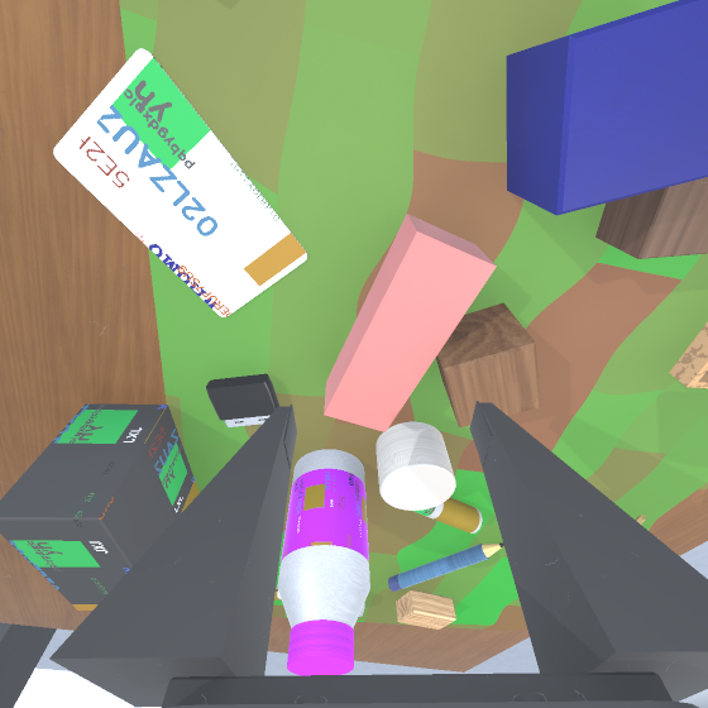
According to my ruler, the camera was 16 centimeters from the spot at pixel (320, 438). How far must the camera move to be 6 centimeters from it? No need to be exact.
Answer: 10 centimeters
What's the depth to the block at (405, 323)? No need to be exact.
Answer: 10 centimeters
